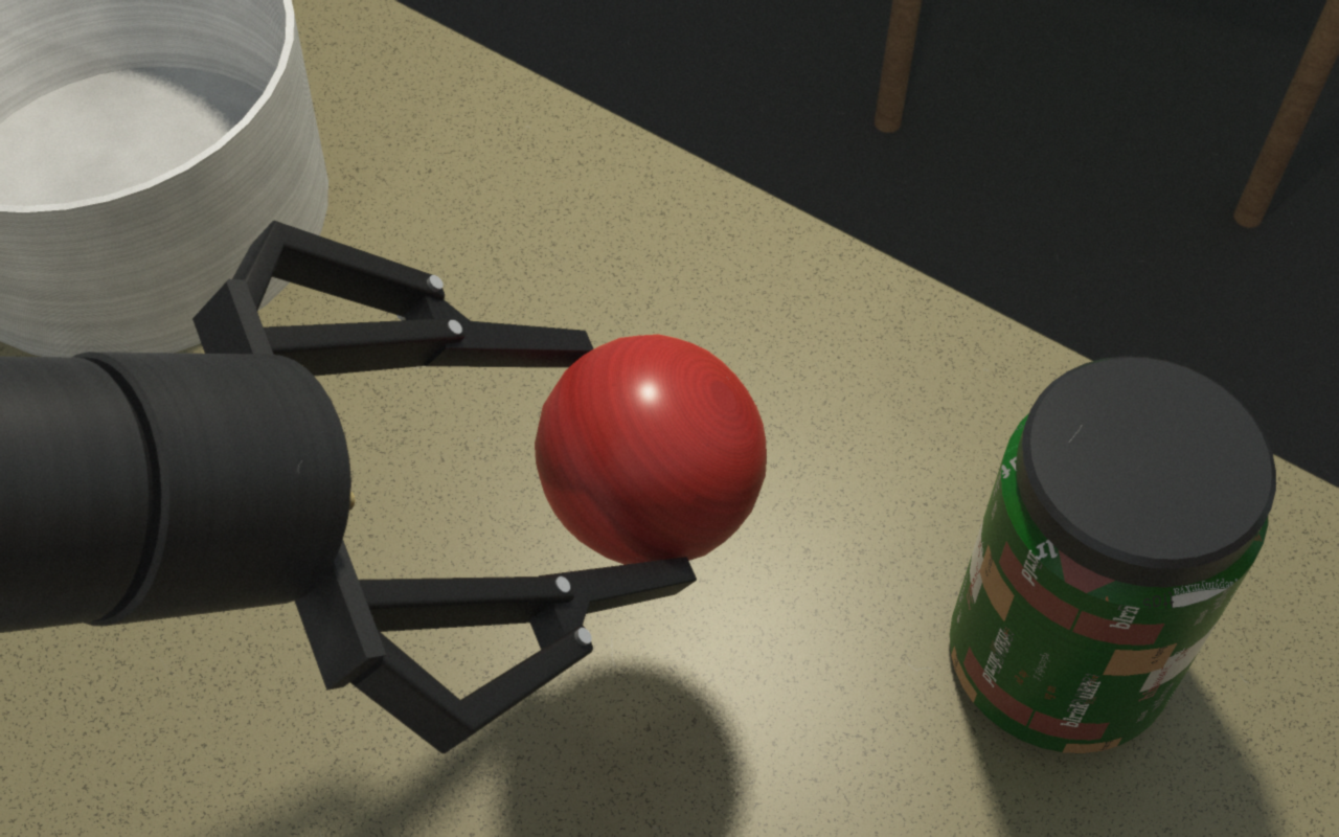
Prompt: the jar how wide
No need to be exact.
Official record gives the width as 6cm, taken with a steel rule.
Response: 6cm

